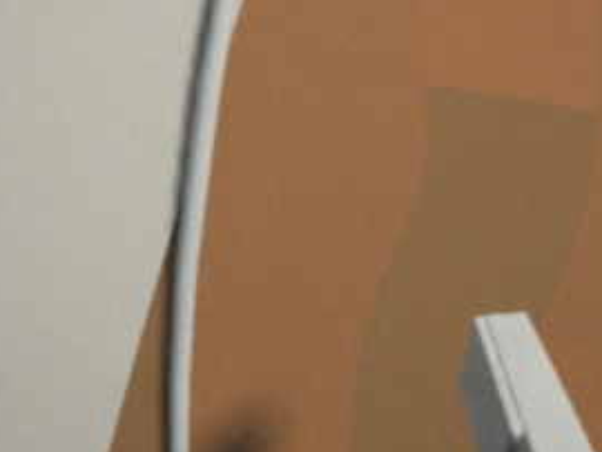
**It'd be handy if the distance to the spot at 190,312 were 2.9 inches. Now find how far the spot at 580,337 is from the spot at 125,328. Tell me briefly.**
It comes to 3.6 inches.

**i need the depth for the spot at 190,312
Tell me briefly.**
It's 4.9 inches away.

